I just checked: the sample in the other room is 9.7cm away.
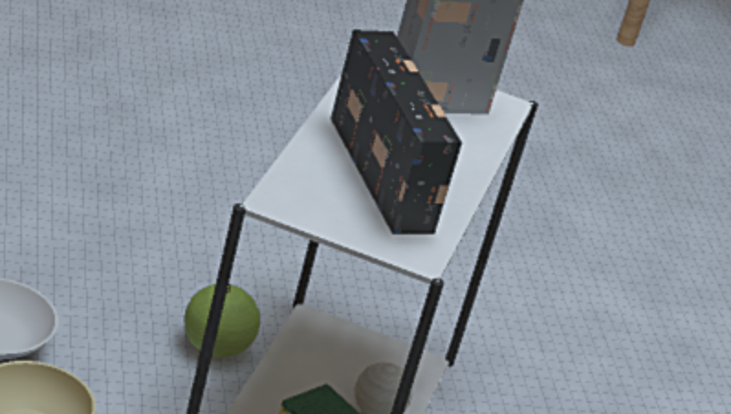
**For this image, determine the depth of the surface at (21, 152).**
202cm

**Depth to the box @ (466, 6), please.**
160cm

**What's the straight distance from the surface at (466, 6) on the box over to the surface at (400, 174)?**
21cm

